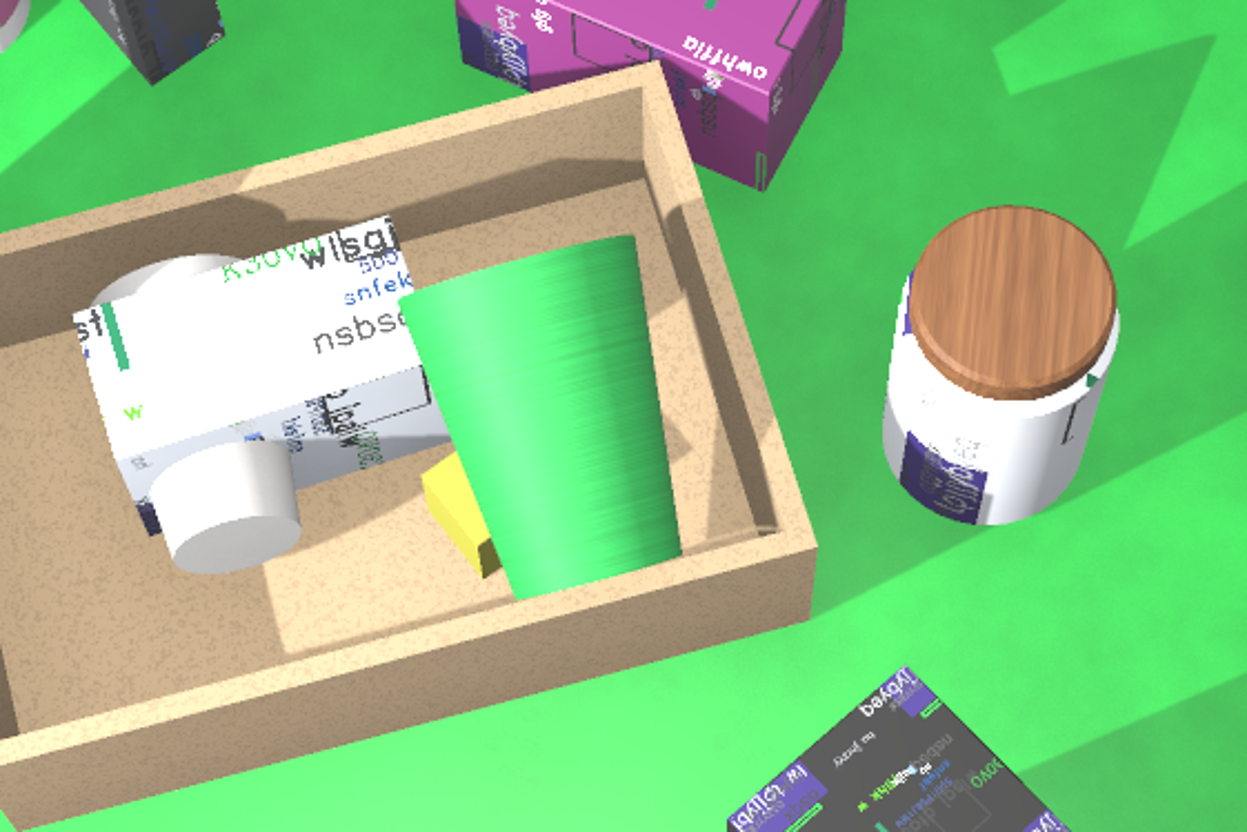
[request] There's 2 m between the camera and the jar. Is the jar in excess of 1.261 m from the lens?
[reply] Yep.
